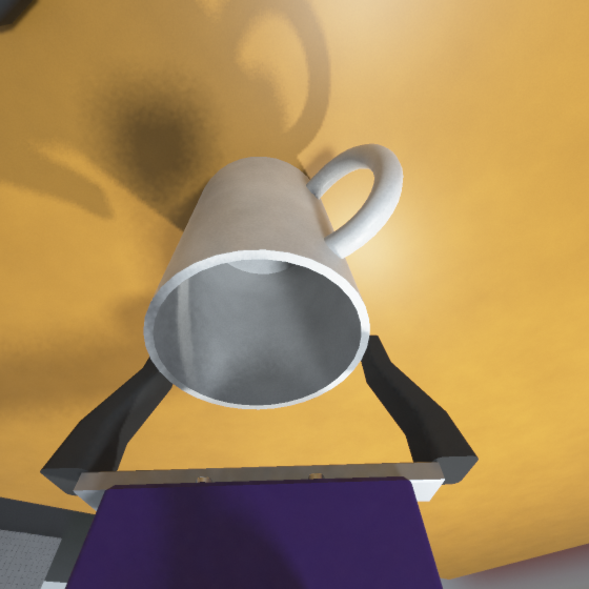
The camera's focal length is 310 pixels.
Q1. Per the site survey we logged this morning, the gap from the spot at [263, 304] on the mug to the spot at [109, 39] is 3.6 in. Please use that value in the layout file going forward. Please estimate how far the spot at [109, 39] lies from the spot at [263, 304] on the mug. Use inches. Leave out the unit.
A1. 3.6

